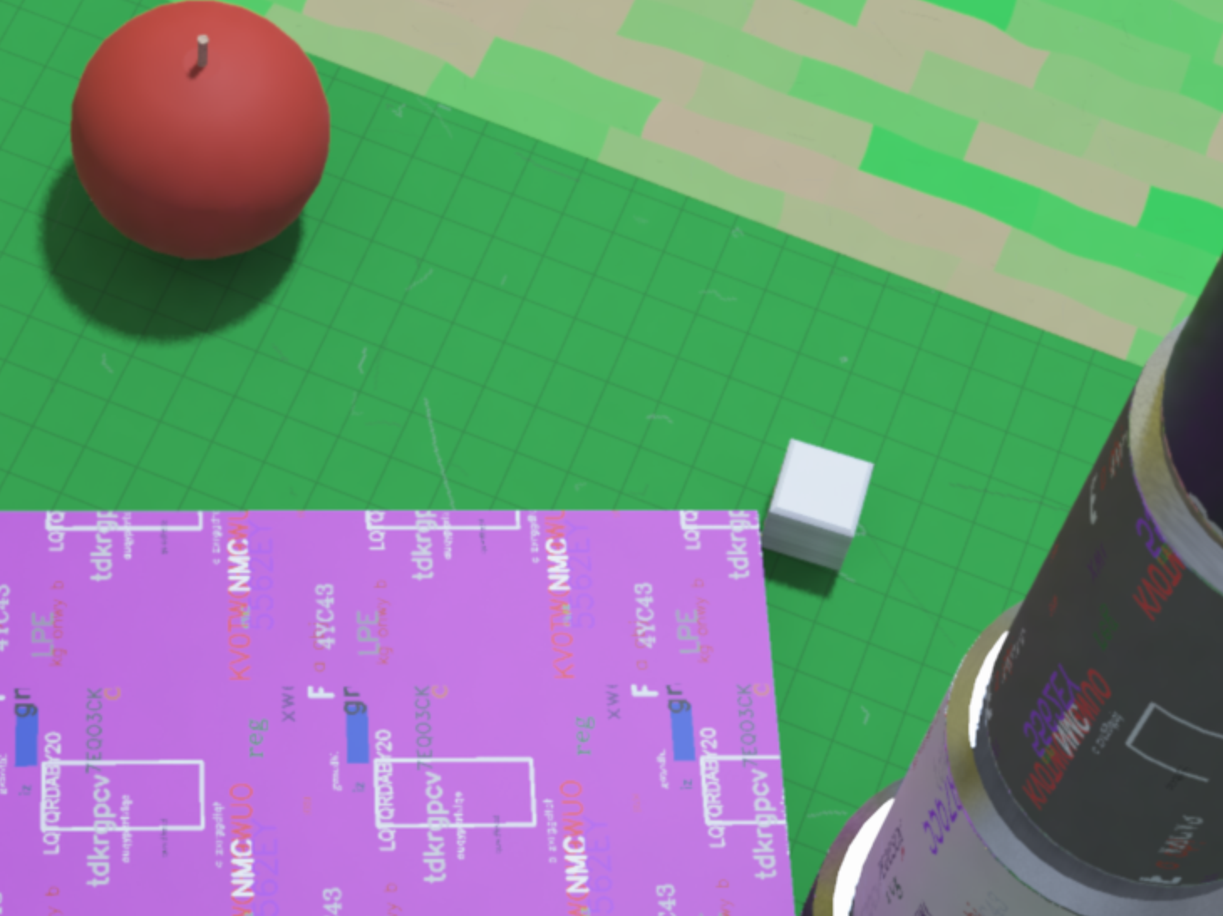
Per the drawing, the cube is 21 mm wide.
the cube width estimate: 21 mm
